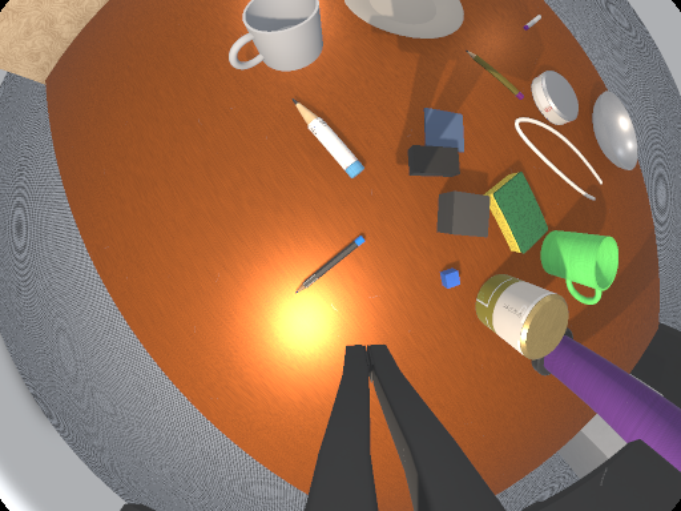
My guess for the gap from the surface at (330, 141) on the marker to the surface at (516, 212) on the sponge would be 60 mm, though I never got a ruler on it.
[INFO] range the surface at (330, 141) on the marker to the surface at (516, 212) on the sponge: 235 mm
